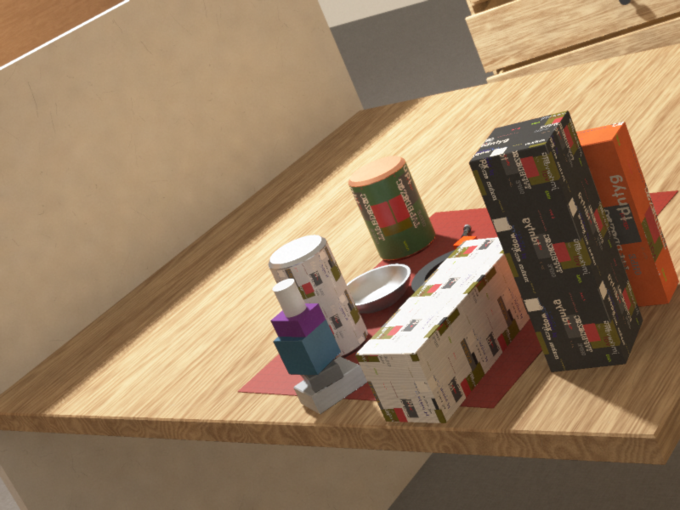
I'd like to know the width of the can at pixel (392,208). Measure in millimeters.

72 mm

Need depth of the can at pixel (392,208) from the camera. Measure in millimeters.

1351 mm

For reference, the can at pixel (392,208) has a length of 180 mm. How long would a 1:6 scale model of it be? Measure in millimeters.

30 mm

